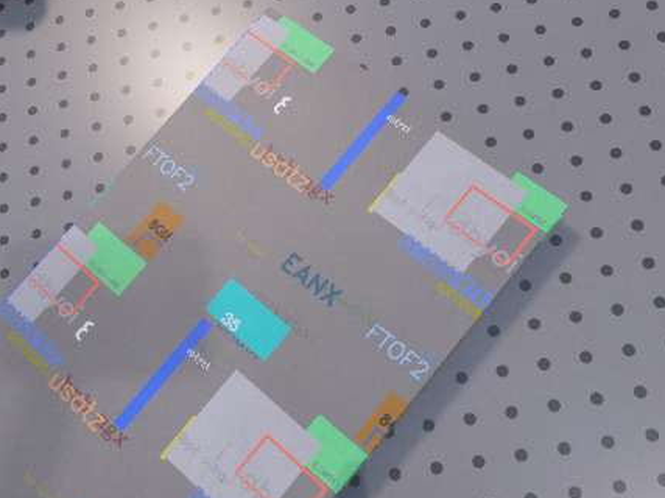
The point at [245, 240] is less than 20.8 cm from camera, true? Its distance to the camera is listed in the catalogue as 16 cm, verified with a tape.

Yes

